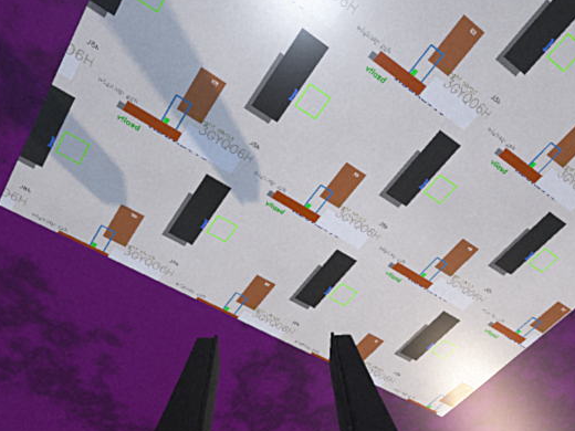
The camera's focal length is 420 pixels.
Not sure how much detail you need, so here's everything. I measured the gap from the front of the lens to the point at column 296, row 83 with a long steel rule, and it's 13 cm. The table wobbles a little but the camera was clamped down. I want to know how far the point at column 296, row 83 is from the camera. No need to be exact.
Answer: 13 cm
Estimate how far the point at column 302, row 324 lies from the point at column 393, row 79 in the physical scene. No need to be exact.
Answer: approximately 10 cm
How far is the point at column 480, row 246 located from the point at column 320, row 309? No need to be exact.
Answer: approximately 7 cm
